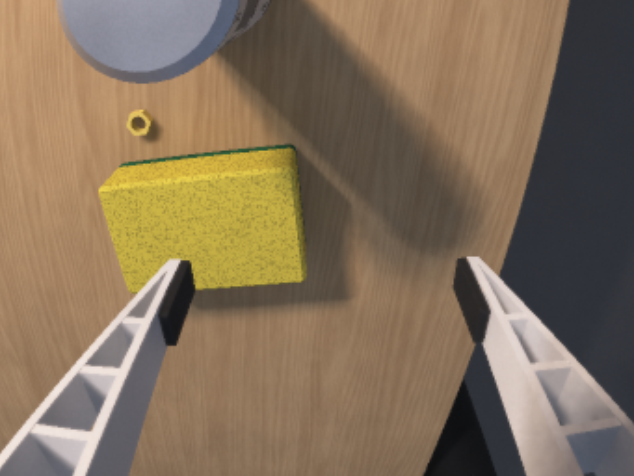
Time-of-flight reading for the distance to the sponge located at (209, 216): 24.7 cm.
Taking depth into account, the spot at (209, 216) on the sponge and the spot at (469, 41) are 16.6 cm apart.
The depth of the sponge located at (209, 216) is 24.7 cm.
